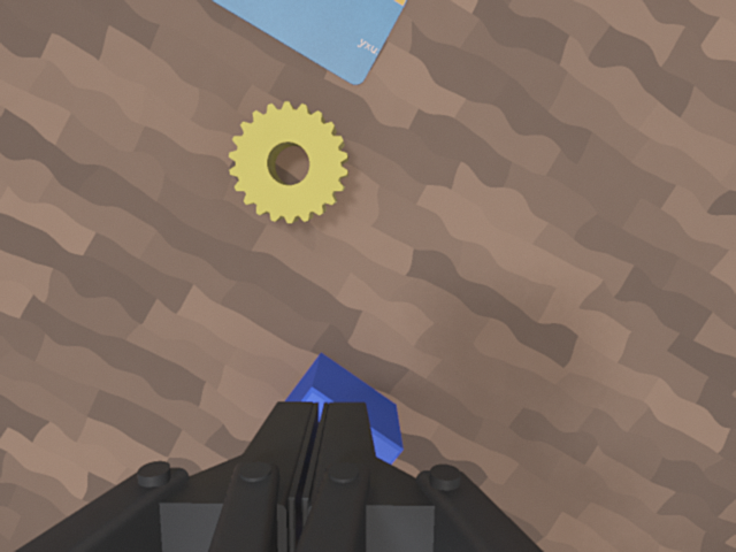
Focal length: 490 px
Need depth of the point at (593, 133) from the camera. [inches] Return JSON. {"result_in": 6.4}
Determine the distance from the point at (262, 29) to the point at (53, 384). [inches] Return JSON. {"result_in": 5.6}
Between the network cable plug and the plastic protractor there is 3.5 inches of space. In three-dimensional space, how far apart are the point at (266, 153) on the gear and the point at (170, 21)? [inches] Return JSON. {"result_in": 2.1}
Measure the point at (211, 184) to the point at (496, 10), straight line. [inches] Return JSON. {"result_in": 4.2}
